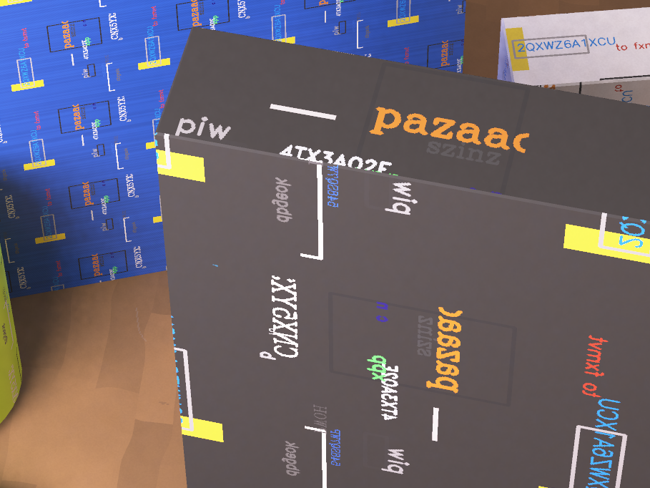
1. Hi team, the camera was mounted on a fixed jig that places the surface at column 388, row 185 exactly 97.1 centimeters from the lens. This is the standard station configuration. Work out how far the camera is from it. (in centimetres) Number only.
97.1
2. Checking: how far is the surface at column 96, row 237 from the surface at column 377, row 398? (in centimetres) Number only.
21
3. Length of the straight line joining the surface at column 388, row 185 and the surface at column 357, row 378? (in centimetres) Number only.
12.7
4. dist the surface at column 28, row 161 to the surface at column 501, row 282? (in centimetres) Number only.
27.1
